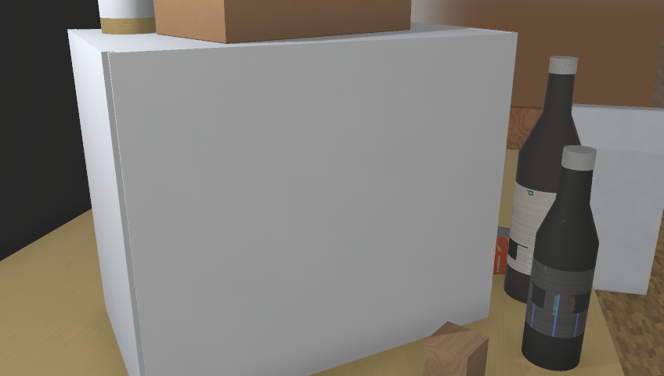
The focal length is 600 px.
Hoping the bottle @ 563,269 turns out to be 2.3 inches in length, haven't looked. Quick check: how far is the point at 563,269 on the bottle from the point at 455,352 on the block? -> around 5.3 inches
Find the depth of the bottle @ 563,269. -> around 23 inches
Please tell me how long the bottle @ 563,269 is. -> around 9.2 inches
